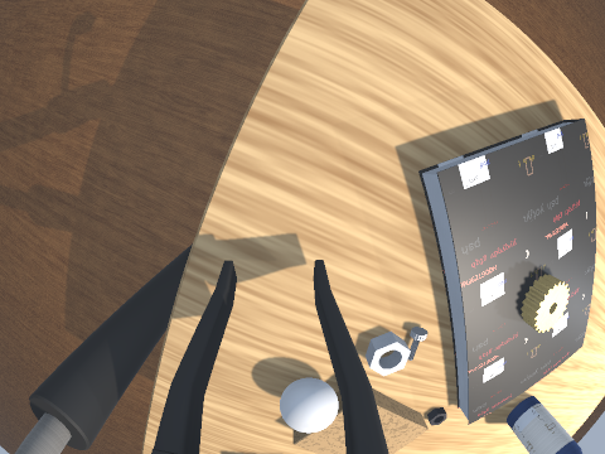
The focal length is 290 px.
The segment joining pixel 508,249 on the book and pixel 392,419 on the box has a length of 14.7cm.
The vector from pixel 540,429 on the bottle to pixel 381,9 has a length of 39.7cm.
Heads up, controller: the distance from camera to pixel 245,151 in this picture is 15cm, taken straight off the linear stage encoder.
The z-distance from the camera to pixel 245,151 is 15cm.
